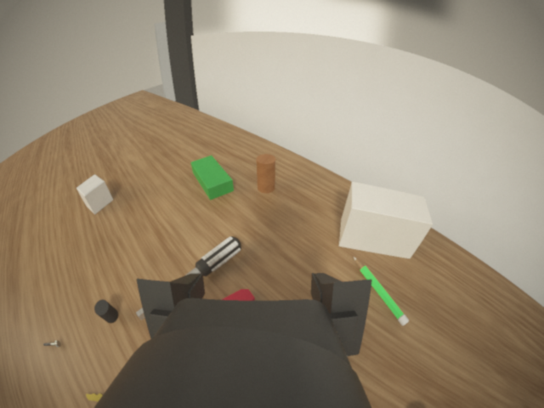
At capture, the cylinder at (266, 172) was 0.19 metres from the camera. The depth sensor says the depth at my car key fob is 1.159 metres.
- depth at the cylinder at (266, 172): 0.19 metres.
